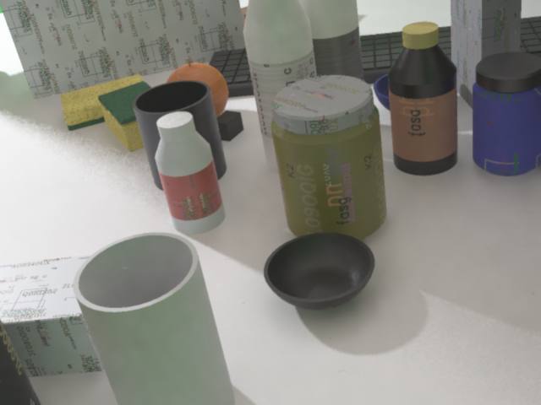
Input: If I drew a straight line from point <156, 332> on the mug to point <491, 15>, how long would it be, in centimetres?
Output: About 45.9 cm.
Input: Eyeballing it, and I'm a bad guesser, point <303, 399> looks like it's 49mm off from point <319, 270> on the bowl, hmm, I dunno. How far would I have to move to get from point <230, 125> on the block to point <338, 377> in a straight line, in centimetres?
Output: About 36.8 cm.
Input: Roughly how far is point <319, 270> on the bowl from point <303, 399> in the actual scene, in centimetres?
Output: About 12.4 cm.
